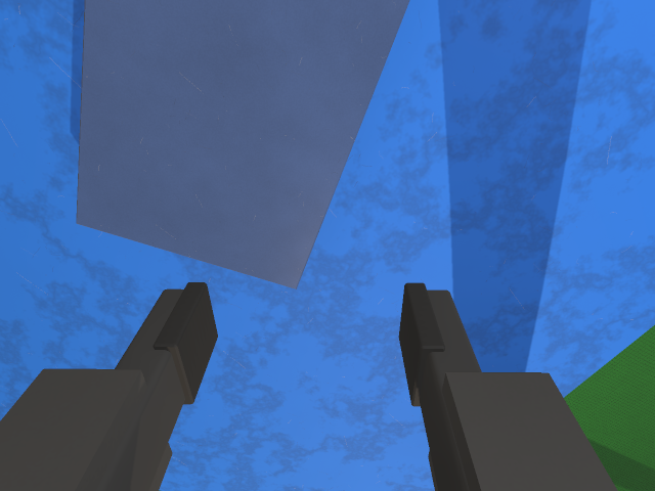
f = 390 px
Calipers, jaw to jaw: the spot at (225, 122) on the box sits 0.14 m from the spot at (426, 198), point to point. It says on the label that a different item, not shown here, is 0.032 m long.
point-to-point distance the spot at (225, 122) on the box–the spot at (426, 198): 0.14 m
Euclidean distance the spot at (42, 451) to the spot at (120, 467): 0.015 m
